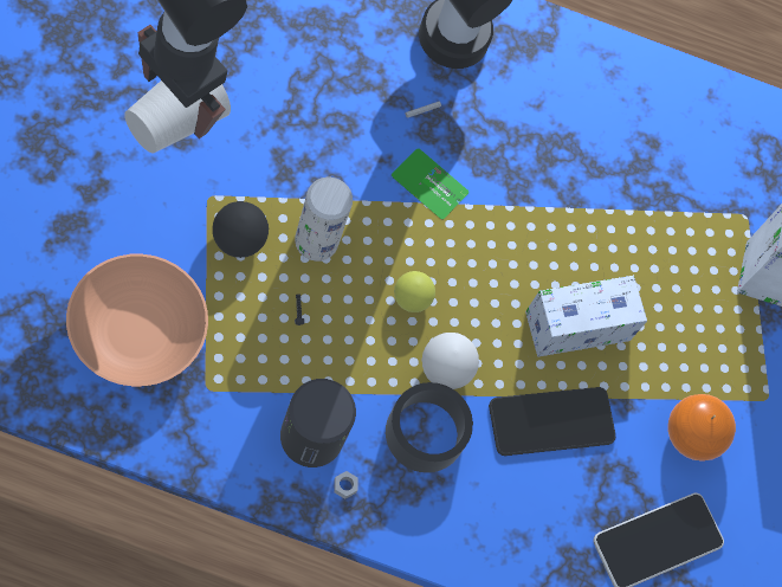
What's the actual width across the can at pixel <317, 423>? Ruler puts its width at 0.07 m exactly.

0.07 m

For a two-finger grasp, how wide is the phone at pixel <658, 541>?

roughly 0.07 m

